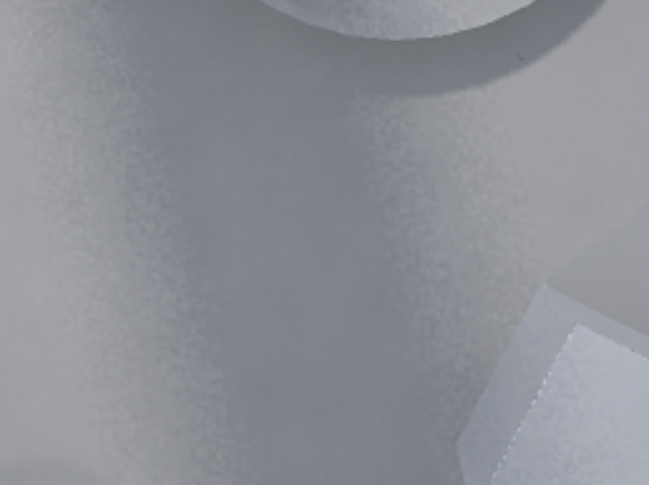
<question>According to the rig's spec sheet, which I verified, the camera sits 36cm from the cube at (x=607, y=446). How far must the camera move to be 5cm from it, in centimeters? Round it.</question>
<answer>31cm</answer>
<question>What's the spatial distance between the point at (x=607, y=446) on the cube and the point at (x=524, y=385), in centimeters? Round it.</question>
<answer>4cm</answer>
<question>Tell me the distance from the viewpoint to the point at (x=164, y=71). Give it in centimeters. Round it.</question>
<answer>43cm</answer>
